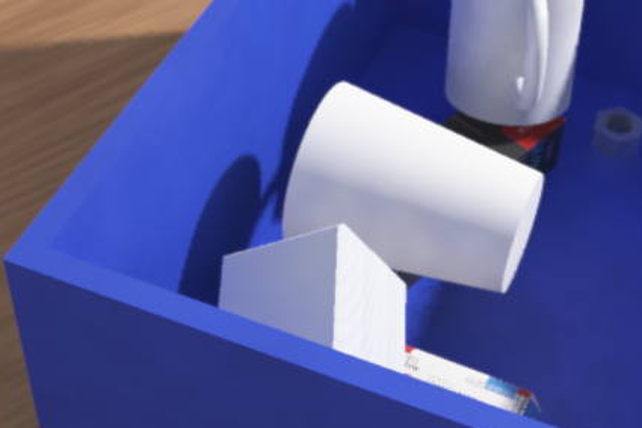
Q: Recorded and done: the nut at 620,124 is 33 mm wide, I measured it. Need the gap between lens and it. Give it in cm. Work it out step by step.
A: Physical span ≈ 3.3 cm, as given
Edges: (593, 129), (641, 136)
Span in pixels = √((641 − 593)² + (136 − 129)²) = 49 px
Focal length ≈ 1350 px
Depth = focal length × physical span / span in pixels = 1350 × 3.3 / 49 = 90.9 cm
